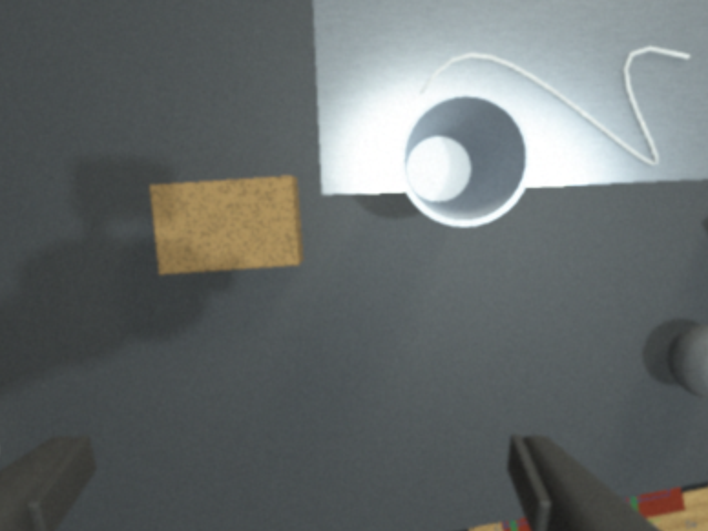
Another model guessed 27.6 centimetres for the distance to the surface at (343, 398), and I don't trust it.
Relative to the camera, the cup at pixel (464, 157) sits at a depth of 38.9 centimetres.
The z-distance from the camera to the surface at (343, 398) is 41.9 centimetres.
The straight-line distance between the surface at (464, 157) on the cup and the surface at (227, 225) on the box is 19 centimetres.
